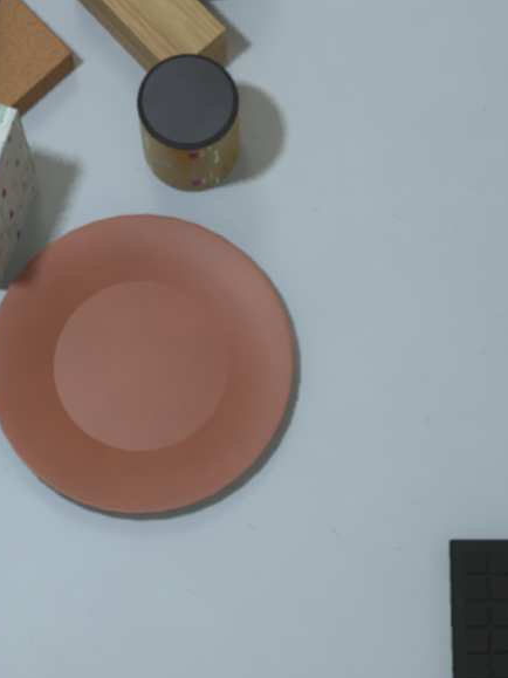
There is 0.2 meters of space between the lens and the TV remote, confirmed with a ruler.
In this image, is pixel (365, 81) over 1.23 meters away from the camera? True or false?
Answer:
true
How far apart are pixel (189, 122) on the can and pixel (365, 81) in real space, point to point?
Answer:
Straight-line distance, pixel (189, 122) on the can to pixel (365, 81): 0.19 meters.
